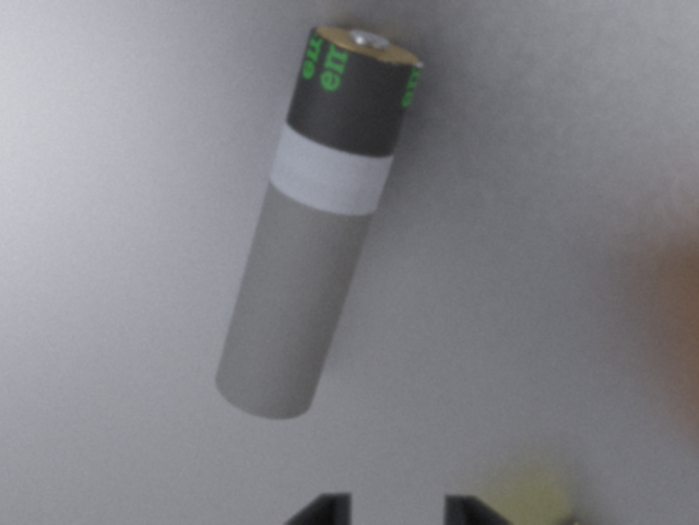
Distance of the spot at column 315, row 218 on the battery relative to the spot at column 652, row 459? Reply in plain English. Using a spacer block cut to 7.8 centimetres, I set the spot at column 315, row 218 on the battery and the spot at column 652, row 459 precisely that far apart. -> 7.8 centimetres
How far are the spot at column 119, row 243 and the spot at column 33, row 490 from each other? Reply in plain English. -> Straight line: 5.1 centimetres.
